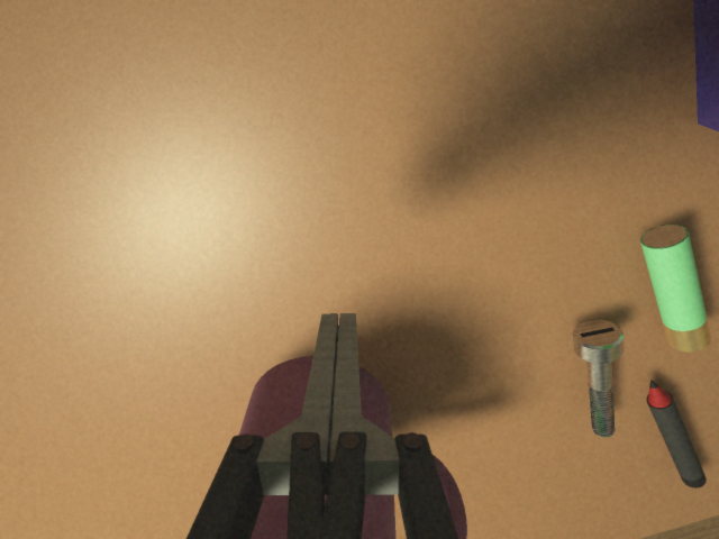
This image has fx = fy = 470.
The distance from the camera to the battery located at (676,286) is 8.3 inches.
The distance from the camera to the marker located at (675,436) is 10.5 inches.
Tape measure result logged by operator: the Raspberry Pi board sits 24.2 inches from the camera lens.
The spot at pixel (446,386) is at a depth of 10.6 inches.
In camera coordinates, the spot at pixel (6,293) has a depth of 9.6 inches.
